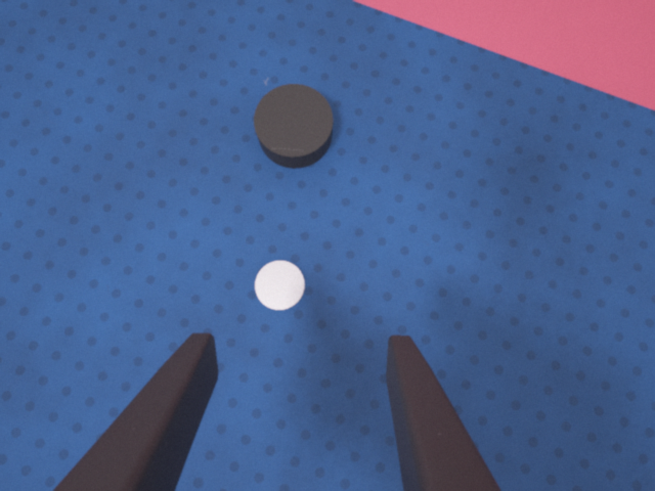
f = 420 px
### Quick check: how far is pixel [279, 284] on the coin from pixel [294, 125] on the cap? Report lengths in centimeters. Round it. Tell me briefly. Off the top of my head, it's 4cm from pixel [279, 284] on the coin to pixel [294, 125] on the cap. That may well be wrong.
The straight-line distance between pixel [279, 284] on the coin and pixel [294, 125] on the cap is 8cm.

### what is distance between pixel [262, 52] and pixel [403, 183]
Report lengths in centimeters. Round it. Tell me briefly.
Straight-line distance, pixel [262, 52] to pixel [403, 183]: 11cm.

